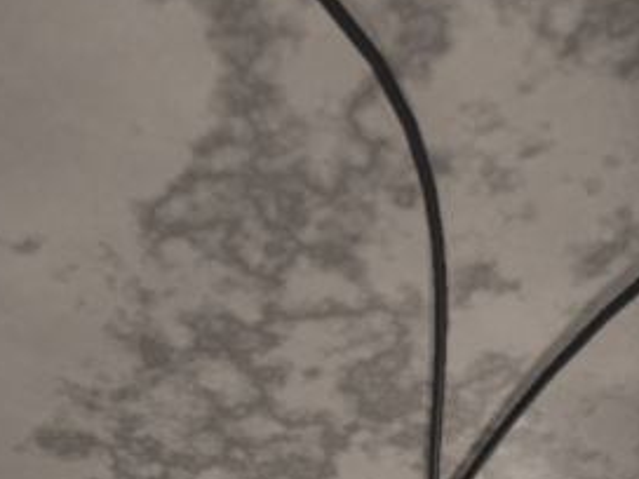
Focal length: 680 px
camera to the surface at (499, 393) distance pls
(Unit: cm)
27.4 centimetres.
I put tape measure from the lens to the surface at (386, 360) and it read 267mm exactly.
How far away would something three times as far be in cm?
80.1 centimetres.
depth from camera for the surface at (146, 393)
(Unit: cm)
28.4 centimetres.
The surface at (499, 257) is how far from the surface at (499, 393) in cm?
7 centimetres.
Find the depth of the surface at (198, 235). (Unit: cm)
23.9 centimetres.
